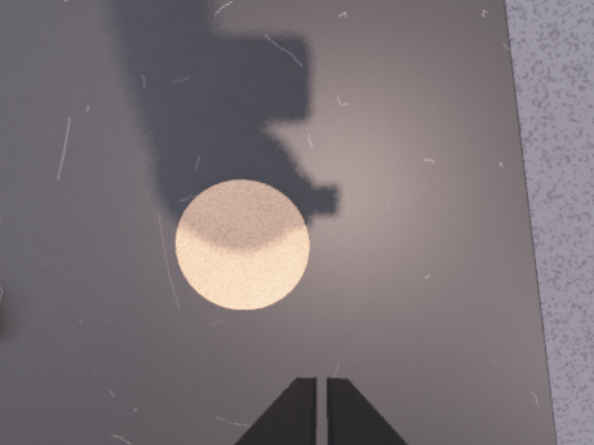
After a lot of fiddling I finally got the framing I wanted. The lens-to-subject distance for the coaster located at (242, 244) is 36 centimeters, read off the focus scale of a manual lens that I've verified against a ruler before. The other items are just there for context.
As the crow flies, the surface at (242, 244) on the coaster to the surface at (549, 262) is 142 centimeters.
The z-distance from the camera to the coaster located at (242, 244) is 36 centimeters.
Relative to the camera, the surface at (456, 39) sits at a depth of 33.5 centimeters.
